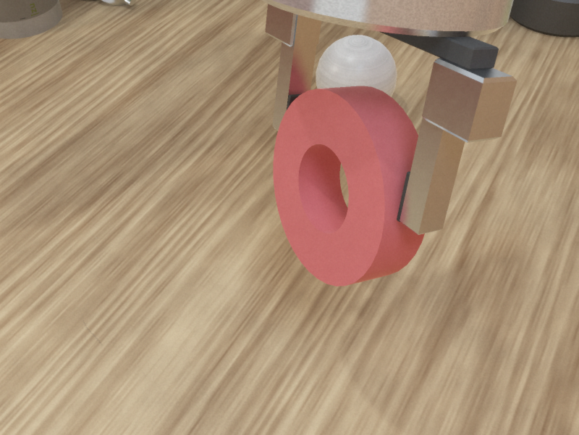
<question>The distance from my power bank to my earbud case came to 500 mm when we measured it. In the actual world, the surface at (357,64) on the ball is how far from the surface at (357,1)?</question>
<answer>259 mm</answer>
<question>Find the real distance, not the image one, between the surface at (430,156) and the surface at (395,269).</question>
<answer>53 mm</answer>
